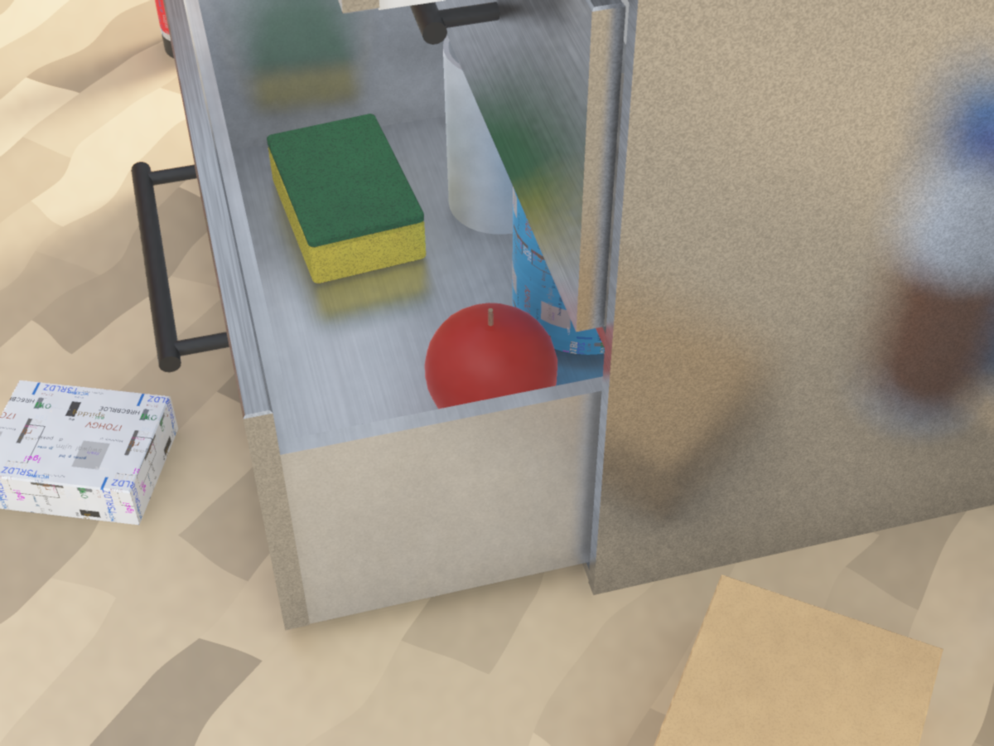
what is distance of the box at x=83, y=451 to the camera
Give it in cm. 73.7 cm
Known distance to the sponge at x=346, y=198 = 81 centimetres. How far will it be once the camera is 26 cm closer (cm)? 55 cm
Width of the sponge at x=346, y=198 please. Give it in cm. 7.3 cm
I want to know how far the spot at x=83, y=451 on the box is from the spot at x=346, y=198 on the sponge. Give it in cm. 21.1 cm
